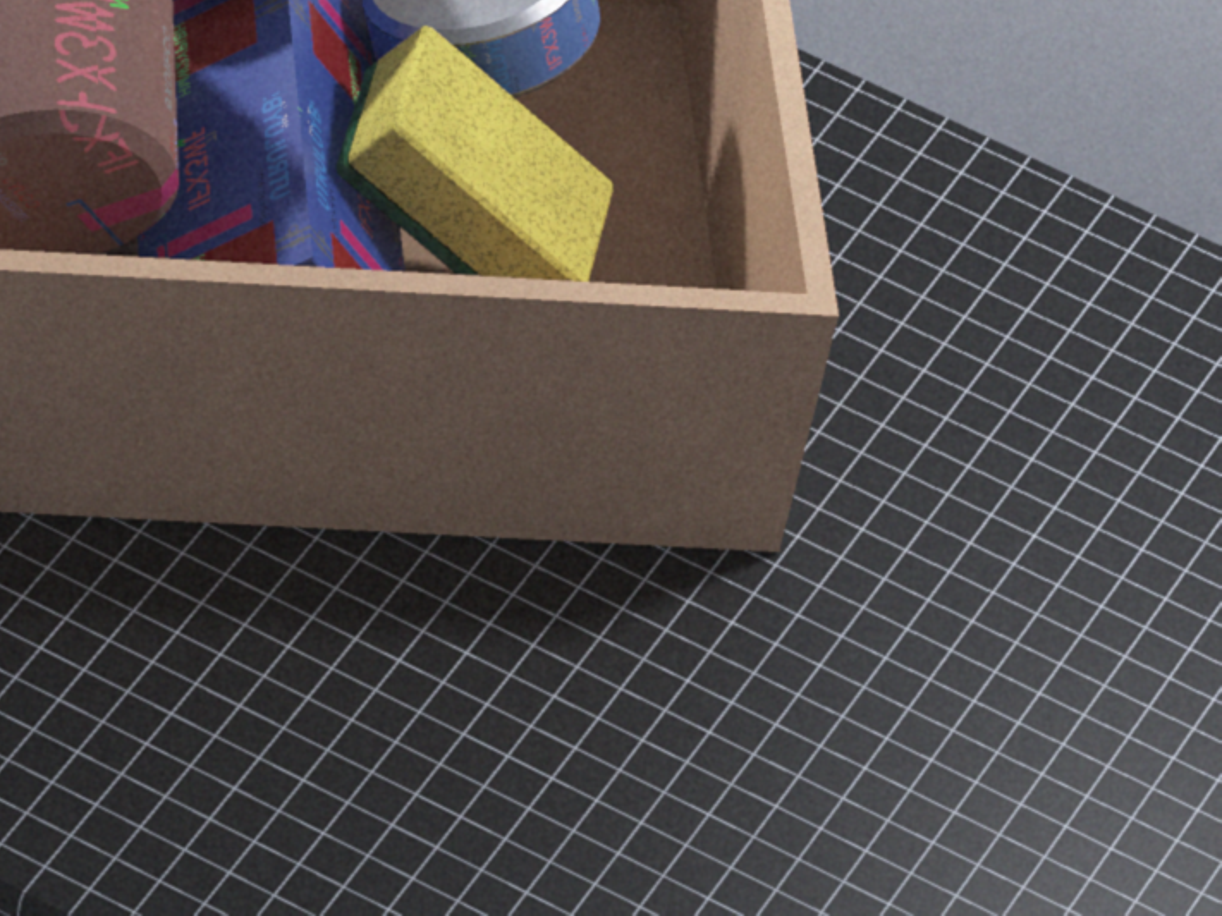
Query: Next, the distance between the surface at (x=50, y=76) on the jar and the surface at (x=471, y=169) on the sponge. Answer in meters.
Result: 0.17
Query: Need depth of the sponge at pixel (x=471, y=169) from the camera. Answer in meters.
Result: 3.11
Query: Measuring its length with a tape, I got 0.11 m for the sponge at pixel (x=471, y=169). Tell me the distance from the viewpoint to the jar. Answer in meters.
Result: 3.09
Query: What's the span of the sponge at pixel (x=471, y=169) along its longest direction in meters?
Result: 0.11
